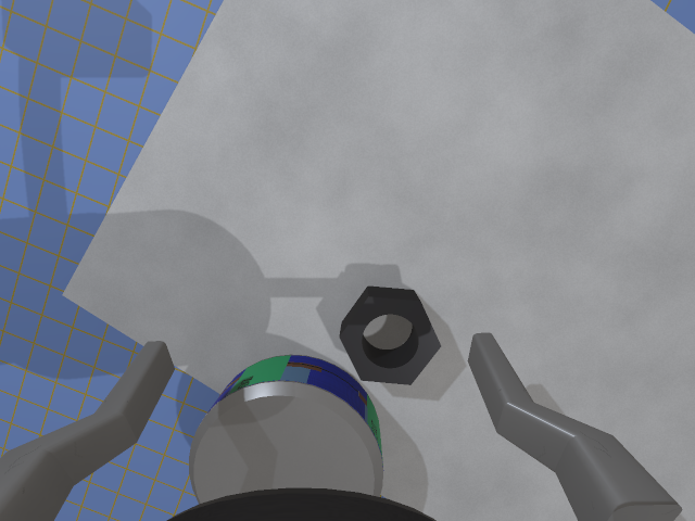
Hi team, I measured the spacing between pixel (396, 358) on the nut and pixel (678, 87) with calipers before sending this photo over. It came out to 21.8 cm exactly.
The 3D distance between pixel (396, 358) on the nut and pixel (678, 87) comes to 21.8 cm.
